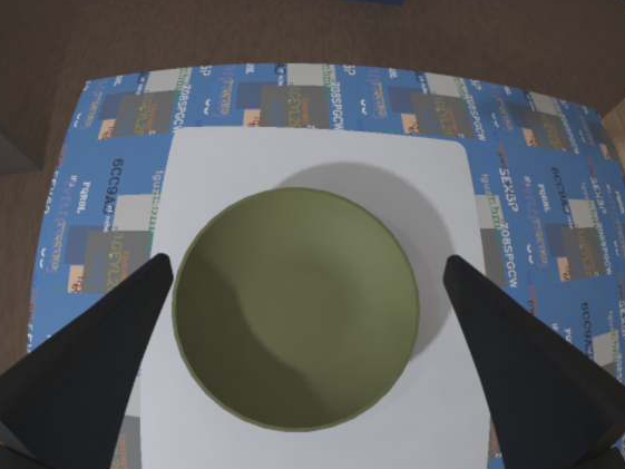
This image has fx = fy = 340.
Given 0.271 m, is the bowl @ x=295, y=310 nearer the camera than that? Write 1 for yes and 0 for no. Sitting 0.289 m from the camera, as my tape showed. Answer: 0
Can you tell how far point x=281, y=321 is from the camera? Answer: 0.285 m
